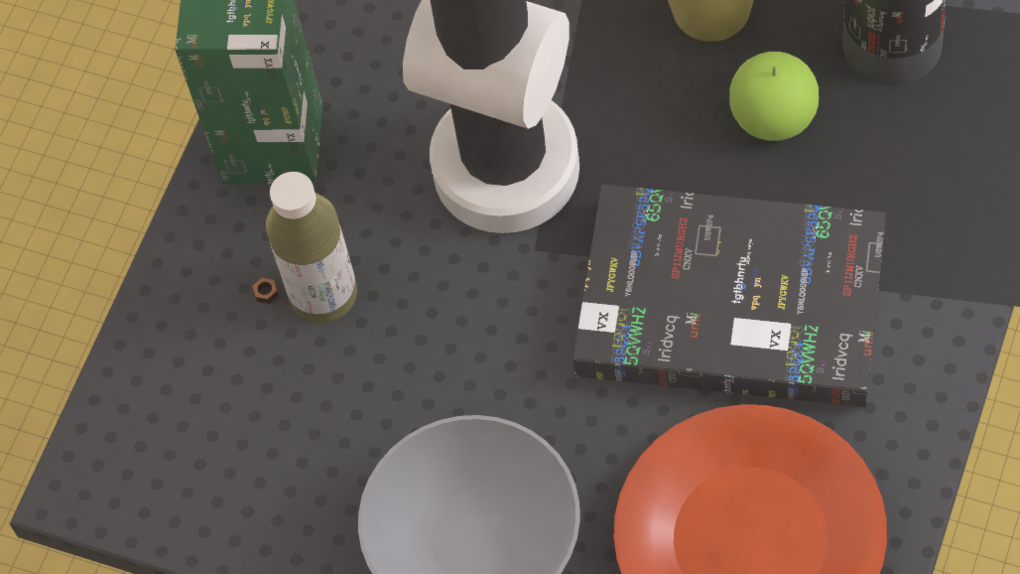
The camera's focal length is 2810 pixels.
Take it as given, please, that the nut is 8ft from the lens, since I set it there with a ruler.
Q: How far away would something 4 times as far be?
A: 32ft
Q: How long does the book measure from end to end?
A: 0.8ft
